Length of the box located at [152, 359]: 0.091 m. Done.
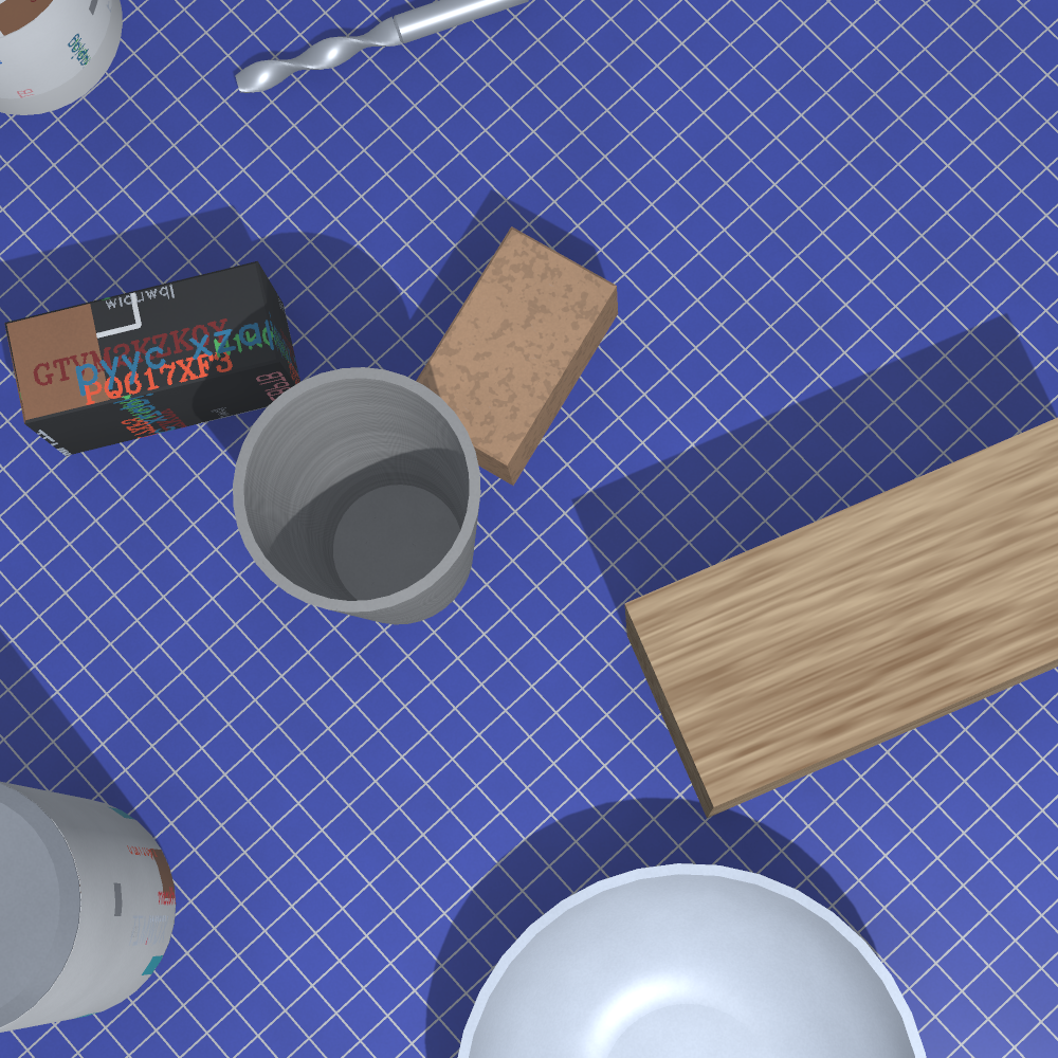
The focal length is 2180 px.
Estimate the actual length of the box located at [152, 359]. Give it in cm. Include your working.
Actual span ≈ 9.1 cm (as stated)
No estimate is needed, so the answer is 9.1 cm.
